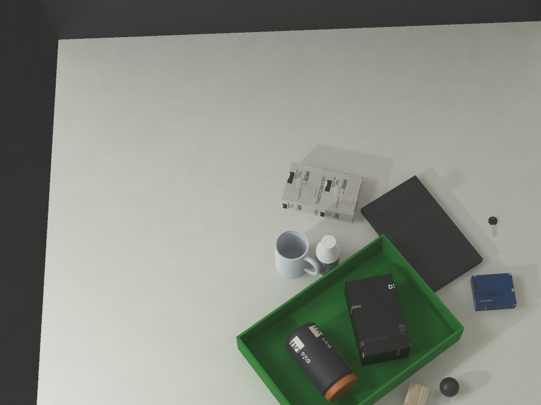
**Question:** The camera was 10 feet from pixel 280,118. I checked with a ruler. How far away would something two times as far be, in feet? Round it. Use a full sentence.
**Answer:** It works out to 20 feet.

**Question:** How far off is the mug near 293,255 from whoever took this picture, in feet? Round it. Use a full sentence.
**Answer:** The distance from the camera to the mug near 293,255 is 9 feet.

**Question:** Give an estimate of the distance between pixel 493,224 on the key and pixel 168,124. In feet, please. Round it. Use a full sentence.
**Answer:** Measured point to point, pixel 493,224 on the key and pixel 168,124 are 3 feet apart.

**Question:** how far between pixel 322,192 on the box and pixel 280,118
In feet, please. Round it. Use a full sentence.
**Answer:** The direct distance between pixel 322,192 on the box and pixel 280,118 works out to 1 foot.

